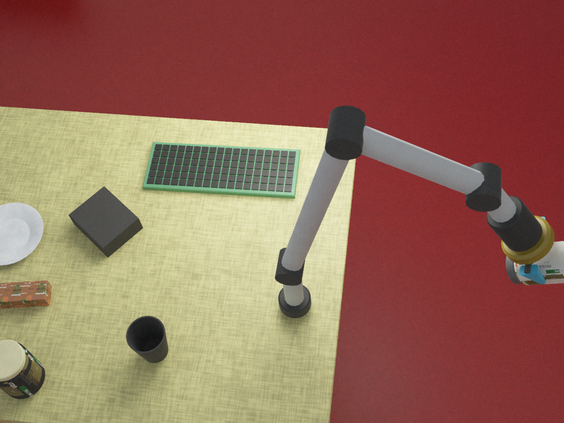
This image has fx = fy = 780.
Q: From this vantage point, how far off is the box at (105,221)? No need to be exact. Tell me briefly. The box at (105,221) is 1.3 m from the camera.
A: From what you told me, 1.3 m.
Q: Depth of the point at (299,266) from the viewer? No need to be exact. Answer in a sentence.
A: The depth is 1.1 m.
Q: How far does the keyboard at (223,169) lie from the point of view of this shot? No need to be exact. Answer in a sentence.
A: The camera is 1.4 m from the keyboard at (223,169).
